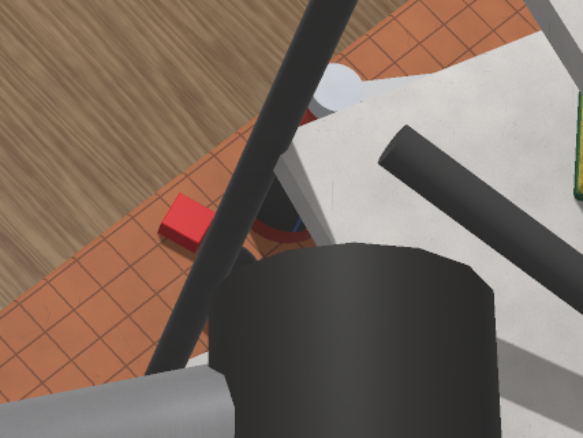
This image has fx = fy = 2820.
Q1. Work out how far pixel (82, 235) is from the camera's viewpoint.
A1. The depth is 2561mm.

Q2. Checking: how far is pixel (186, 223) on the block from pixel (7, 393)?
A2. Straight line: 147mm.

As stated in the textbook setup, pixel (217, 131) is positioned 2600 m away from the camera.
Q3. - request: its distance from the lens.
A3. About 2641mm, going by the photo. Is 2600 m a typo?

